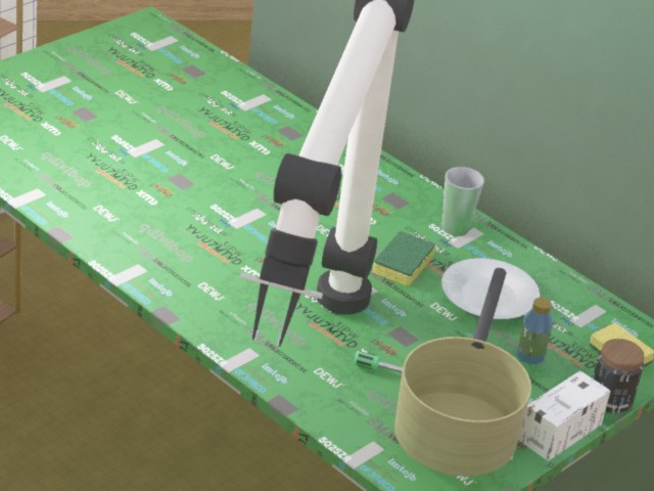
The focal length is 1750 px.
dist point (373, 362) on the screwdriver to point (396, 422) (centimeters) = 15
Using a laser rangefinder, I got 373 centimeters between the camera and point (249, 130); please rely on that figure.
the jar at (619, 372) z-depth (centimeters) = 305
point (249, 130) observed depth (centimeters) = 373
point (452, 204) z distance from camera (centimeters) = 345
